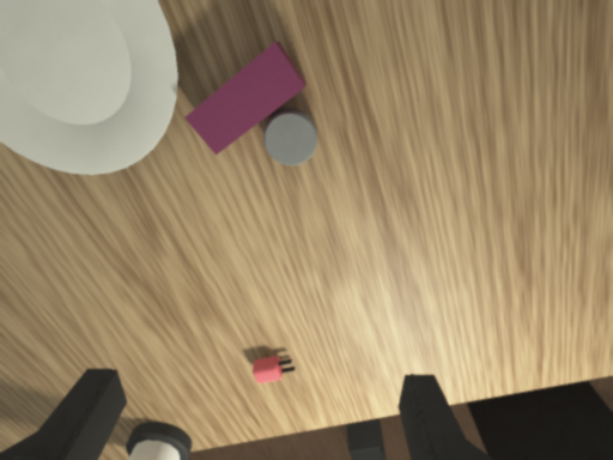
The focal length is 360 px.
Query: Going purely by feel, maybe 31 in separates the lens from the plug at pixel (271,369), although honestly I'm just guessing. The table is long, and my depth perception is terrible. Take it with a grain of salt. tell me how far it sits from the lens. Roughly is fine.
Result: Roughly 16 in.
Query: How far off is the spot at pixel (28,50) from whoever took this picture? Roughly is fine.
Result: Roughly 11 in.
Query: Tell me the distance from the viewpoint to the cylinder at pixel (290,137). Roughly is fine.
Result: Roughly 11 in.
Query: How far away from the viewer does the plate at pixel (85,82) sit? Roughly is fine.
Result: Roughly 11 in.
